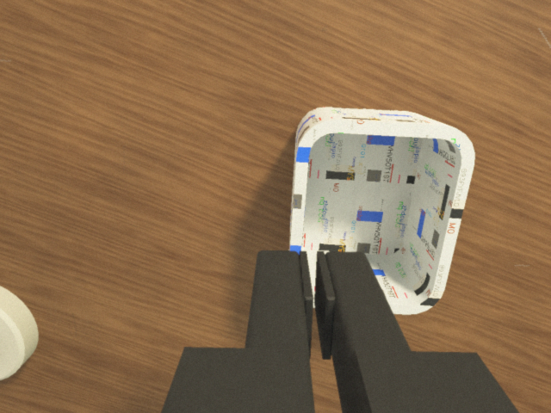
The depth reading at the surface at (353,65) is 232 mm.
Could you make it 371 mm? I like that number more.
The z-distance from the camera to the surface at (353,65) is 232 mm.
